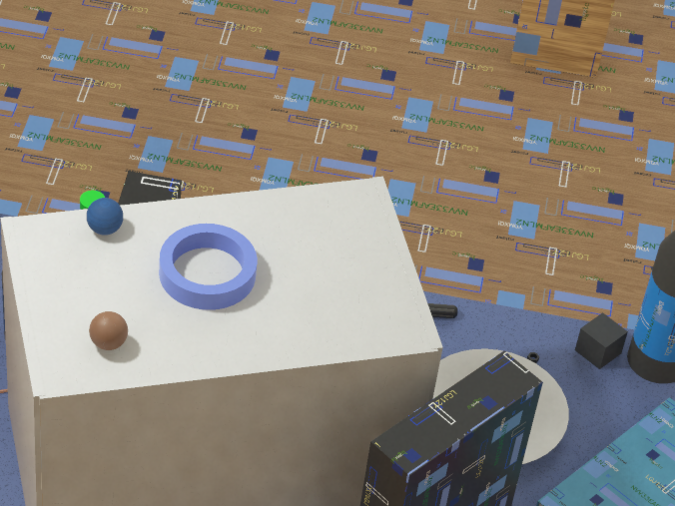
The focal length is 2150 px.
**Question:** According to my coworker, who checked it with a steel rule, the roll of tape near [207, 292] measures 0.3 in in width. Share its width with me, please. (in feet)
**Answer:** About 0.3 feet, going by the photo. Is 0.3 in a typo?

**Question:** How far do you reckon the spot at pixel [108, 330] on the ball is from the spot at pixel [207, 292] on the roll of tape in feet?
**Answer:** ~0.4 feet

